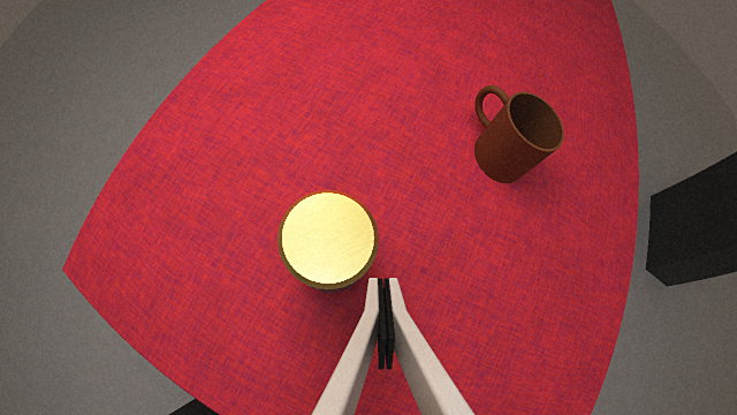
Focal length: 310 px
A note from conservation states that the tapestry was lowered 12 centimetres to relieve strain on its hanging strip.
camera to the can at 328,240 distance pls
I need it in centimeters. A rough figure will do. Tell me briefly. The camera is 21 centimetres from the can at 328,240.
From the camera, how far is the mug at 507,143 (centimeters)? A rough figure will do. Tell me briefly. 30 centimetres from the camera.
